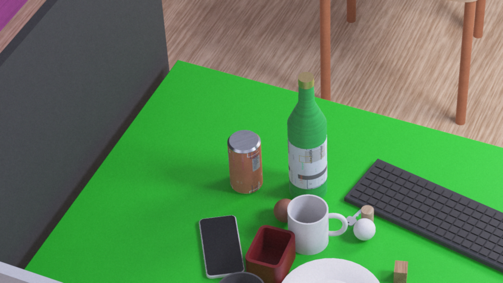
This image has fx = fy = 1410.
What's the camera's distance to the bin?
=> 2.72m
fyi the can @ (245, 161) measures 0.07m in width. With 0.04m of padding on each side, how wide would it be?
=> 0.15m
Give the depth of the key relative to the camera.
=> 2.97m
